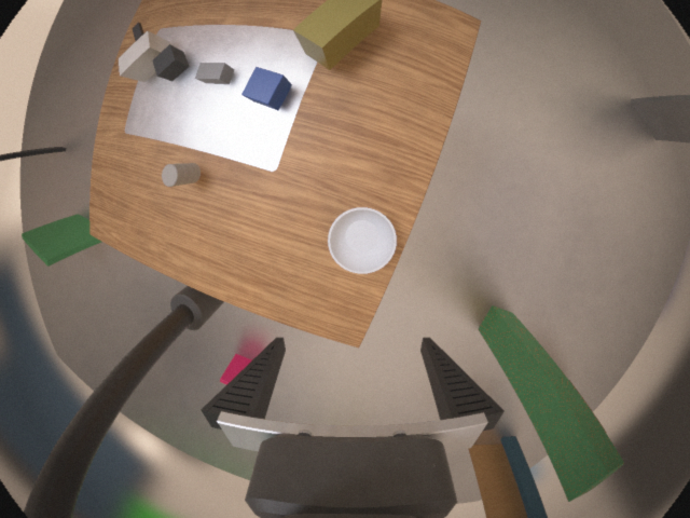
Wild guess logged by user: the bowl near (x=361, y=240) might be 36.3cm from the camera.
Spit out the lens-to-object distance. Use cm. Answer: 40
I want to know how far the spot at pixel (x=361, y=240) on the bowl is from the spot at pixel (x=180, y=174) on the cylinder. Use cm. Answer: 31
